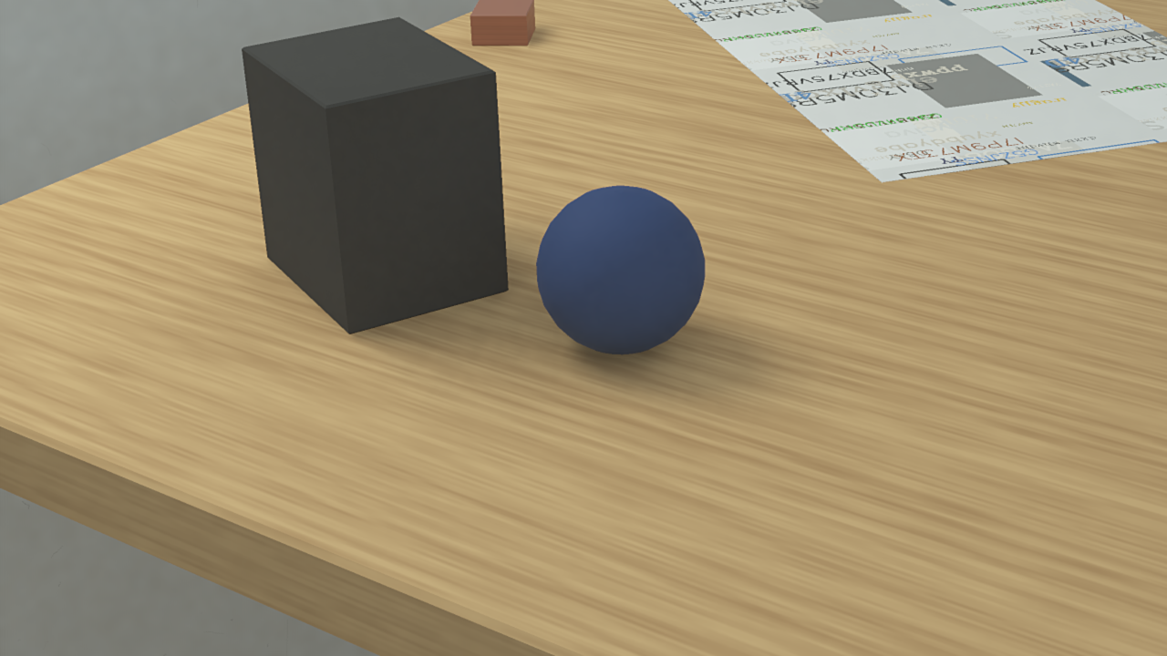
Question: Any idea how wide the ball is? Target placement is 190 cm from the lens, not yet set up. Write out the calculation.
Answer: Distance from the camera ≈ 59.2 cm
Edges: (536, 270), (704, 270)
Span in the image = 704 - 536 = 168 px
Focal length ≈ 1800 px
Physical span = distance from the camera · span in the image / focal length = 59.2 · 168 / 1800 = 5.5 cm
